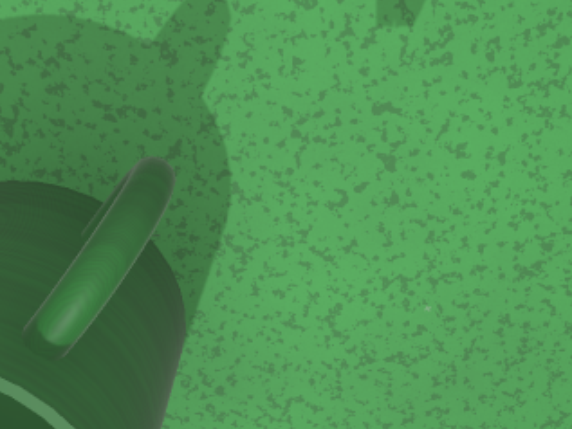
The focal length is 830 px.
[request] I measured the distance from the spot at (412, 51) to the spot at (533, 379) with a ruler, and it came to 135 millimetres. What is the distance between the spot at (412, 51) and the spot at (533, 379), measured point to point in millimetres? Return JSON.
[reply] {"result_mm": 135}
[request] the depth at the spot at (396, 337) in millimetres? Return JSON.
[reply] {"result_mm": 303}
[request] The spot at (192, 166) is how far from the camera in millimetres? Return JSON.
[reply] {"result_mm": 278}
